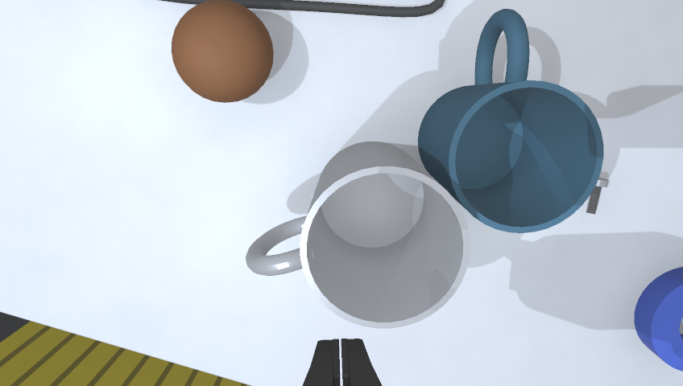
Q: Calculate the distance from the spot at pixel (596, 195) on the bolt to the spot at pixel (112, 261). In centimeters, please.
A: Estimated: 32.9 cm.
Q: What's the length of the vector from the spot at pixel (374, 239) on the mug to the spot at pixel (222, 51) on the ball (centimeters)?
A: Roughly 15.3 cm in a straight line.
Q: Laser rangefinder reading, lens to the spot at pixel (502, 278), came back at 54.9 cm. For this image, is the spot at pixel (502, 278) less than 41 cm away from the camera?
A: No
